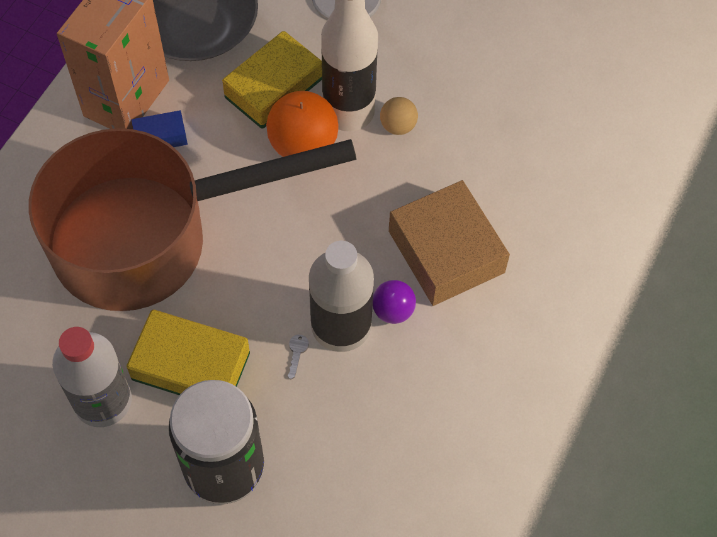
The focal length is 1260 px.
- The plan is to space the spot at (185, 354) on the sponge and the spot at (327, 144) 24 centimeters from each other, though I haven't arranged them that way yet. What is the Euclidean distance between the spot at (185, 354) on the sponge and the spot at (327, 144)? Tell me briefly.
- 28.3 centimeters or so.
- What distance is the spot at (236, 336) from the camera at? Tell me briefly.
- The spot at (236, 336) sits about 128 centimeters away.
